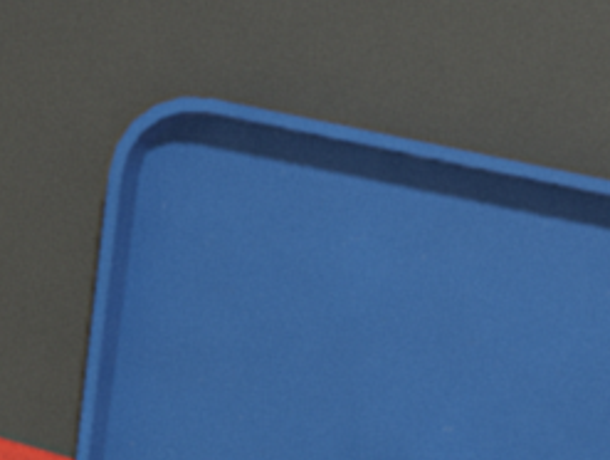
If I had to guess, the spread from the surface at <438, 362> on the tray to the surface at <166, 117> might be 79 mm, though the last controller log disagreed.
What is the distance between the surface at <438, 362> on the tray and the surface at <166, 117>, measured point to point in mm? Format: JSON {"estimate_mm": 104}
